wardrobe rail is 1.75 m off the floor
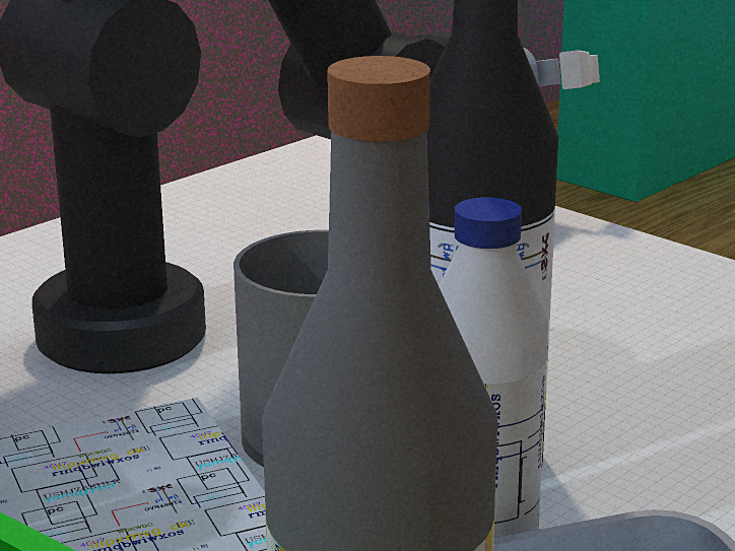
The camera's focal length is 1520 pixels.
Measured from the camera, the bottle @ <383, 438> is 0.45 m away.
